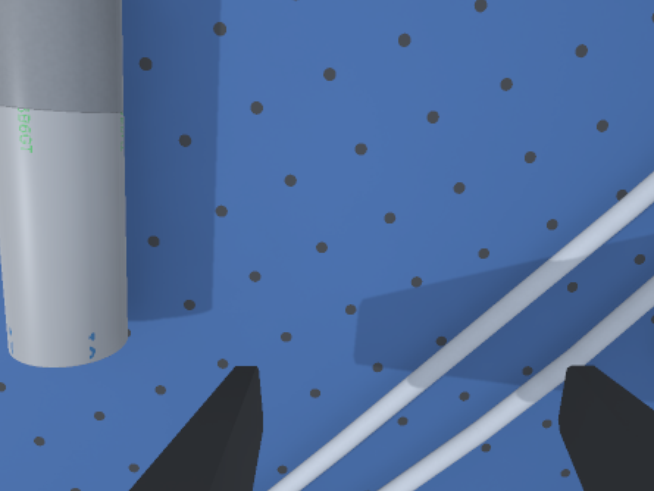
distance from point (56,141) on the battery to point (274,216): 42 mm
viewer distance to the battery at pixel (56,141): 88 mm
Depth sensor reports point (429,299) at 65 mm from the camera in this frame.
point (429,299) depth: 65 mm
